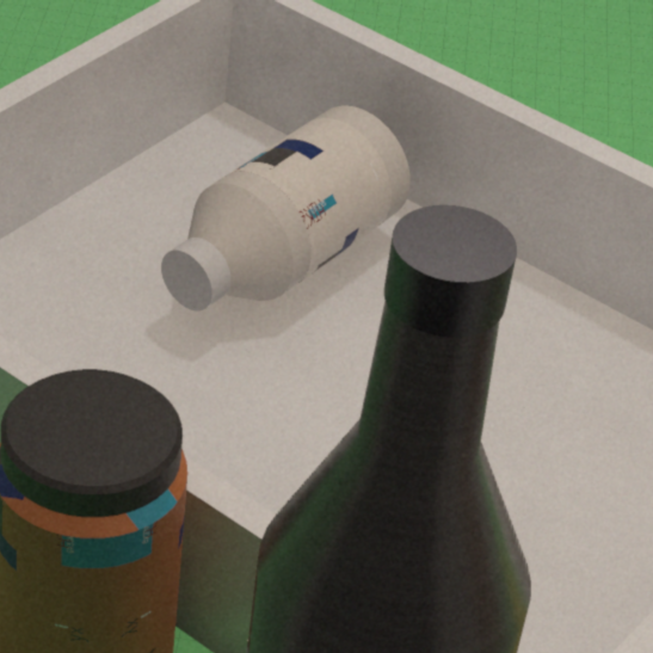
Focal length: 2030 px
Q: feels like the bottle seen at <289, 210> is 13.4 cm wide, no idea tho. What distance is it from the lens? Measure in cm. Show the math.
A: Physical span ≈ 5.8 cm
Edge pixels: (247, 162), (318, 268)
Span in pixels = sqrt((318 - 247)^2 + (268 - 162)^2) = 128 px
Depth = focal length * physical span / span in pixels = 2030 * 5.8 / 128 = 92.0 cm
